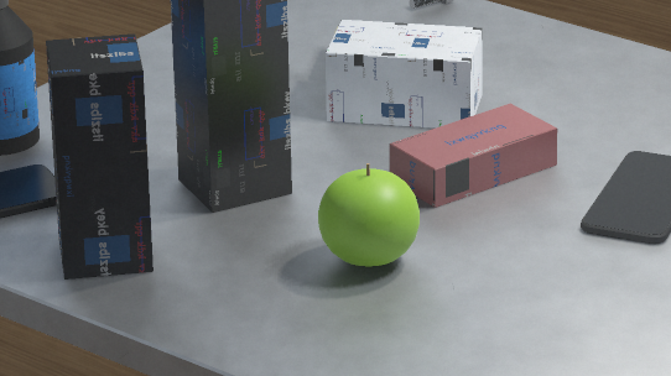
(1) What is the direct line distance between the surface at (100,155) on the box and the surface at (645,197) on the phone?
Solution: The distance is about 46 cm.
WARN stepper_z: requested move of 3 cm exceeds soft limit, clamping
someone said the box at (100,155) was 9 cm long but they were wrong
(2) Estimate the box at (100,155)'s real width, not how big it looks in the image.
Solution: roughly 7 cm
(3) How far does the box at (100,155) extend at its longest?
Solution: My estimate is 19 cm.
